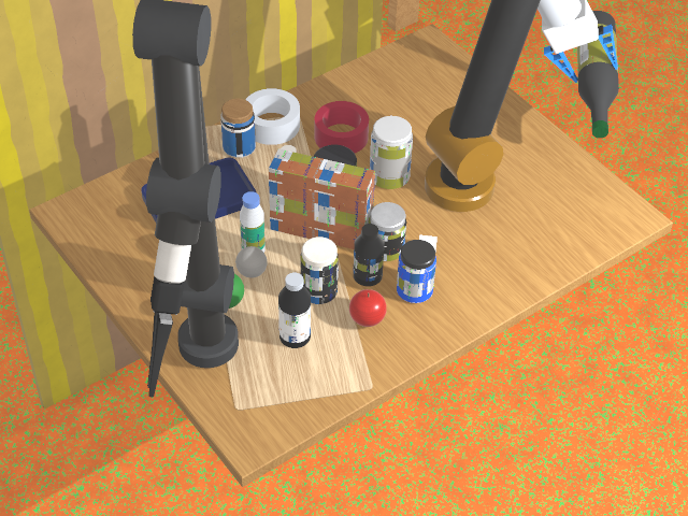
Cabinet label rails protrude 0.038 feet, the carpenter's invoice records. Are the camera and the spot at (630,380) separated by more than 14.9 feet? nope
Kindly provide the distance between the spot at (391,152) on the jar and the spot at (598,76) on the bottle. 1.4 feet
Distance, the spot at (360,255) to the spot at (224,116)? 1.4 feet
